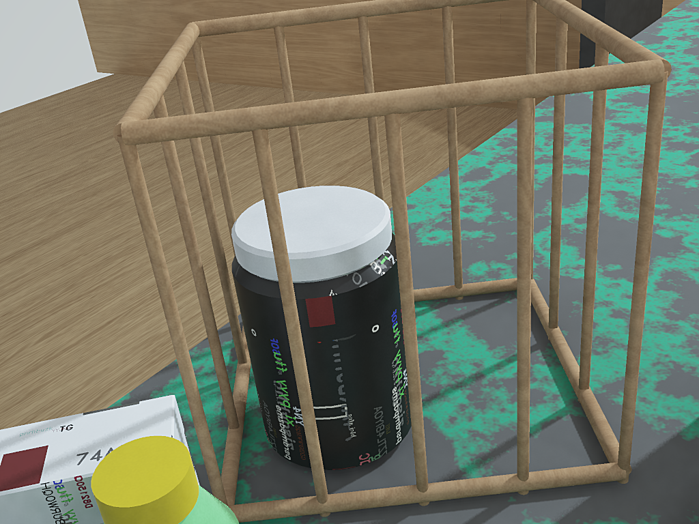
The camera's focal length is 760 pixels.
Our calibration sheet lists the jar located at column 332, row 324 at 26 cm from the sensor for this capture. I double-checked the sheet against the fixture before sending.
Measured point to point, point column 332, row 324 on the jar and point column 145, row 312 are 162.4 cm apart.
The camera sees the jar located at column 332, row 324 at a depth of 26 cm.
